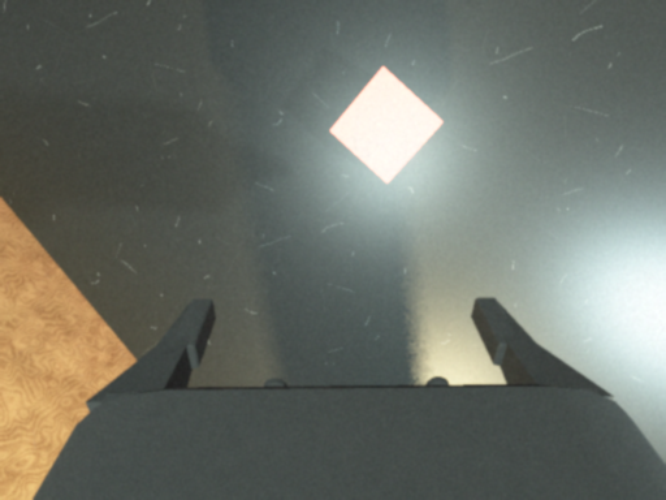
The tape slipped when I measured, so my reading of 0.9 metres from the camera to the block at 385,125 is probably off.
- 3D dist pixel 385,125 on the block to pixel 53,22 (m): 0.22
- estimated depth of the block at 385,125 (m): 0.2
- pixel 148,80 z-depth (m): 0.25
